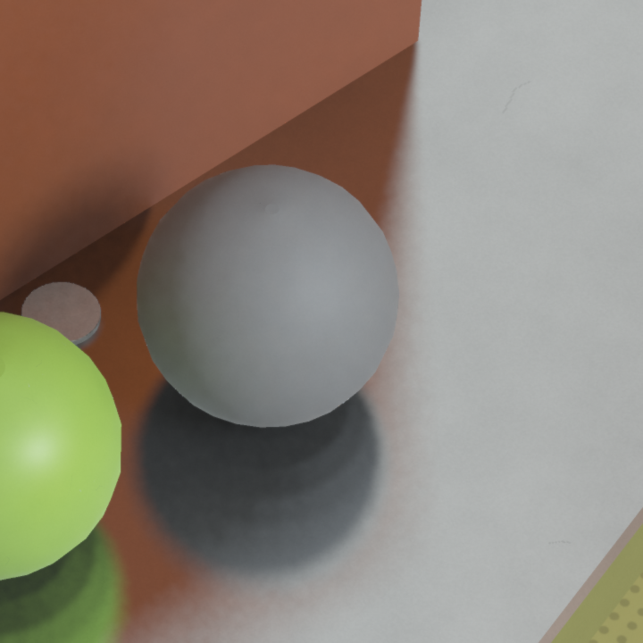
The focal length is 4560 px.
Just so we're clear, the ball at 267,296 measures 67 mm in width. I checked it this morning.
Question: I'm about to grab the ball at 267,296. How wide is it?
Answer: Edge to edge, the ball at 267,296 spans 67 mm.

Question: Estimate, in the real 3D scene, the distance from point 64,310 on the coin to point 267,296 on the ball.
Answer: The direct distance between point 64,310 on the coin and point 267,296 on the ball works out to 89 mm.

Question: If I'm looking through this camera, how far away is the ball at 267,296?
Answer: The z-distance from the camera to the ball at 267,296 is 1147 mm.

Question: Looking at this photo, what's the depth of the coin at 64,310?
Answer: The depth of the coin at 64,310 is 1220 mm.

